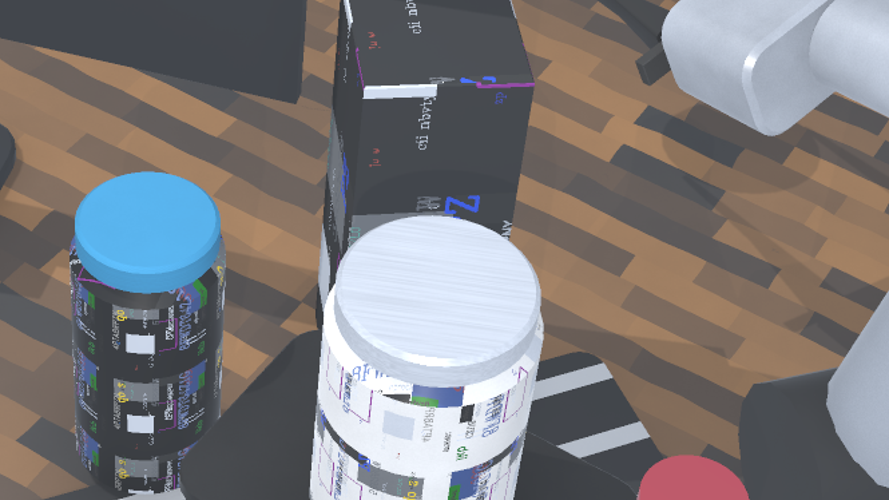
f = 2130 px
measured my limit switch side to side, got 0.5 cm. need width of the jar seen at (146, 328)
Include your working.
Depth ≈ 87.6 cm
Opposite edges: (72, 332), (222, 332)
Size in the image = 222 − 72 = 150 px
Real size = depth × size in the image ÷ focal length = 87.6 × 150 ÷ 2130 = 6.2 cm
